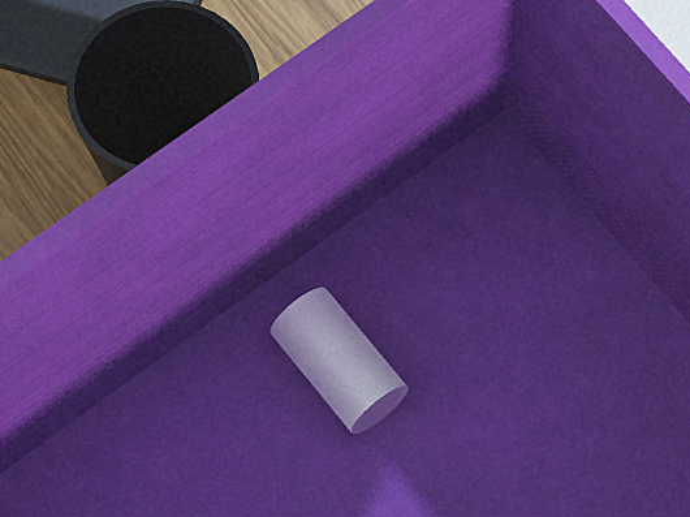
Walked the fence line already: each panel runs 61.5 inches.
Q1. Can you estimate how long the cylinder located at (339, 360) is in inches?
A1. 2.3

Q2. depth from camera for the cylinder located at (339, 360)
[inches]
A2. 40

